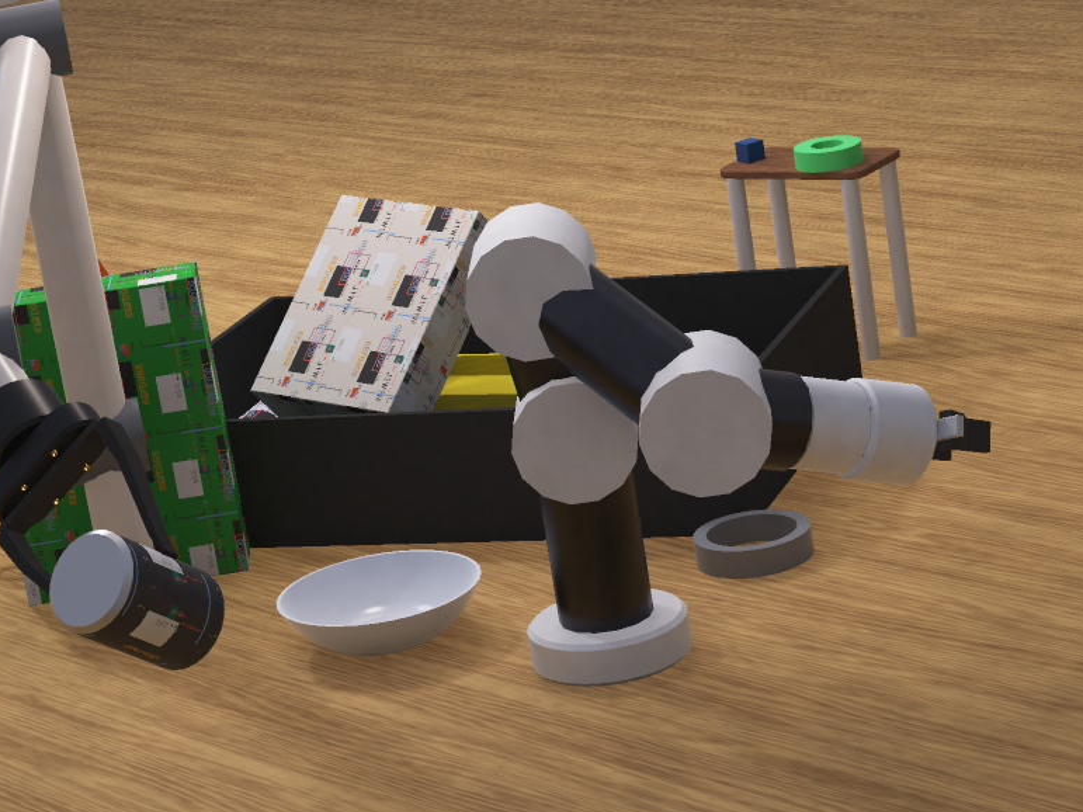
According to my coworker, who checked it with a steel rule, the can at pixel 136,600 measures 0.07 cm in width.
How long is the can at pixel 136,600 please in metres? 0.12m
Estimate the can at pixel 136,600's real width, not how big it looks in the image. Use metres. 0.07 cm can't be right. It looks like about 0.07m.
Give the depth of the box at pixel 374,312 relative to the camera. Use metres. 3.11m
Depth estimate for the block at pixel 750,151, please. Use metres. 3.38m
